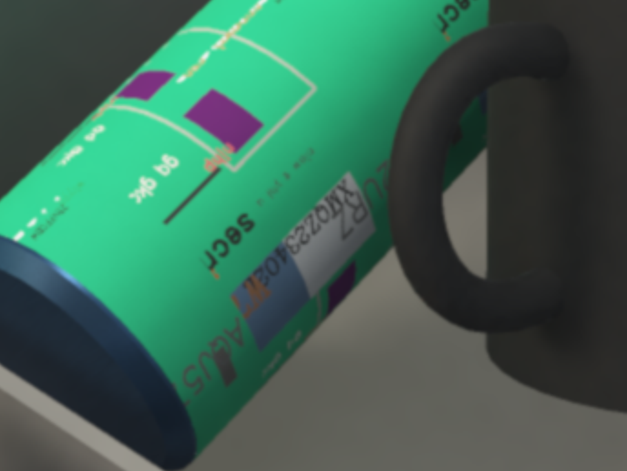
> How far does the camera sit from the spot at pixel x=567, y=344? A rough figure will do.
The spot at pixel x=567, y=344 has a depth from the camera of 0.39 m.
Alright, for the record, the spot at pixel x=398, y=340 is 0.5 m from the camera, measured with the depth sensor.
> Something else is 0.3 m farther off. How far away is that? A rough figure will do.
Going by the figure you gave, it's 0.8 m.
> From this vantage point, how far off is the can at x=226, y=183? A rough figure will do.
Measured from the camera, the can at x=226, y=183 is 0.41 m away.
